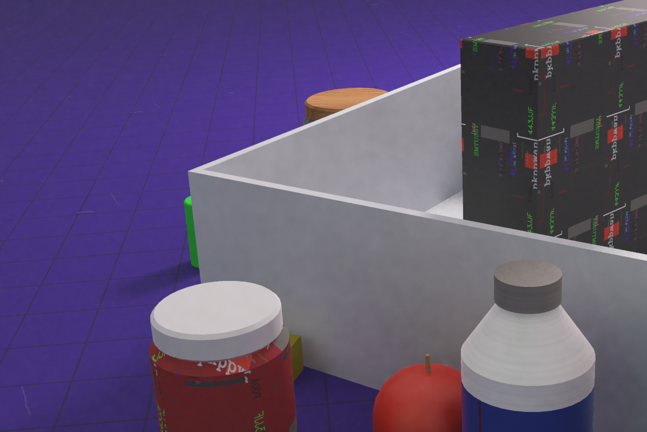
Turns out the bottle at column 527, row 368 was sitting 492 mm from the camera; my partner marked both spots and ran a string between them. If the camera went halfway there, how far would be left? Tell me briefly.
Going by the figure you gave, it's 246 mm.
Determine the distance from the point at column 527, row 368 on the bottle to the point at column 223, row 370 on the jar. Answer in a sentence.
The segment joining the point at column 527, row 368 on the bottle and the point at column 223, row 370 on the jar has a length of 162 mm.
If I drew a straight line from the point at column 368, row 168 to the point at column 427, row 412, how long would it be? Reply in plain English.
Straight-line distance, the point at column 368, row 168 to the point at column 427, row 412: 384 mm.
